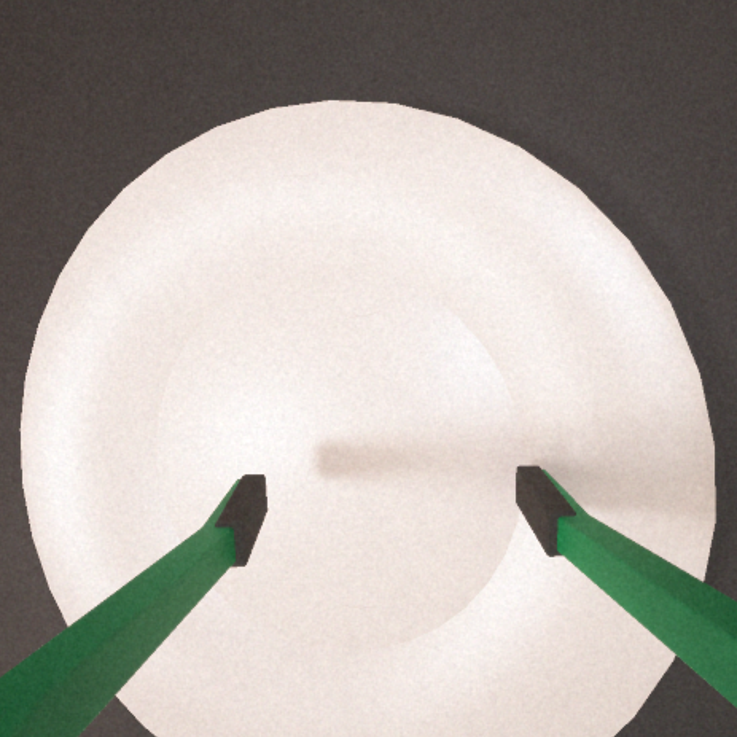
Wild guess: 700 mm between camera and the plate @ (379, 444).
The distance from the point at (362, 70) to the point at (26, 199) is 144 mm.
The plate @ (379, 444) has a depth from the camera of 184 mm.
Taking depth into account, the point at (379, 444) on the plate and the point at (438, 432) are 20 mm apart.
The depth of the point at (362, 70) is 182 mm.
